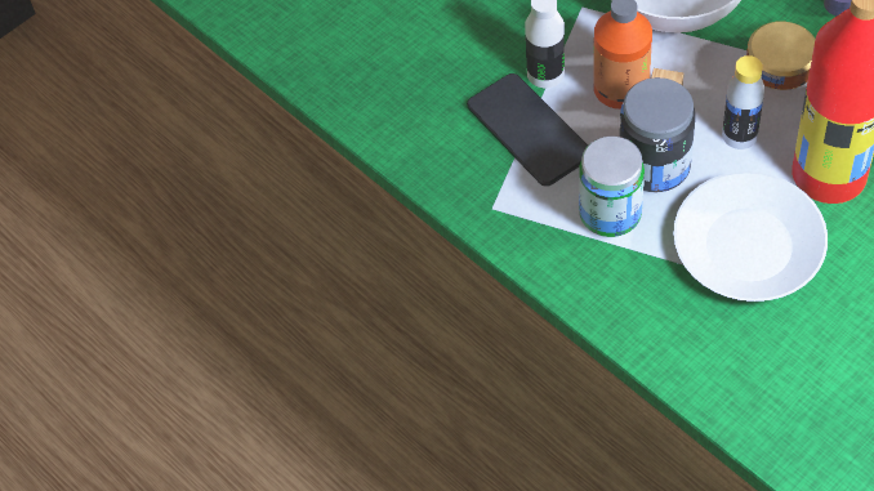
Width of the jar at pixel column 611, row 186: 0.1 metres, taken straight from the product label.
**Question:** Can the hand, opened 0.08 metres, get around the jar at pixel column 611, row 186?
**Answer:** no

